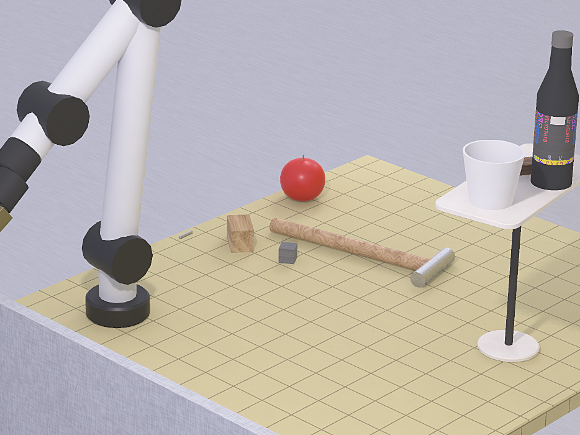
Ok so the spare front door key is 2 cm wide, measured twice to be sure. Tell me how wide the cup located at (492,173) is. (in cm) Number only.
8

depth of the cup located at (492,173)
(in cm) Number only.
288

